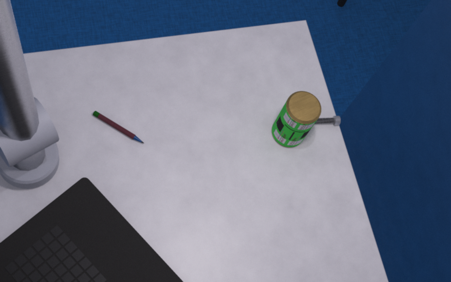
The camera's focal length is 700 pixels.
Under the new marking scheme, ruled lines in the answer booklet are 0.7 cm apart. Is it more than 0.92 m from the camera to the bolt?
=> yes
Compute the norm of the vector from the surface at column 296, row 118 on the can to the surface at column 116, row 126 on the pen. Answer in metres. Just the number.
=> 0.34
